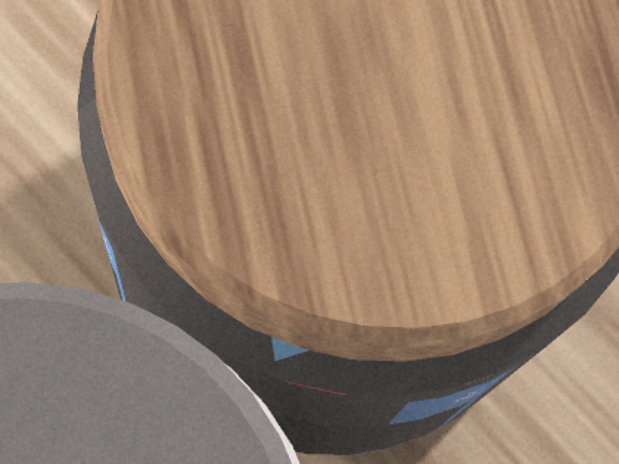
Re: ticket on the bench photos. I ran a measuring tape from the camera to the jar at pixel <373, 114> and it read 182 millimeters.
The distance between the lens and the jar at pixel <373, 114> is 182 millimeters.
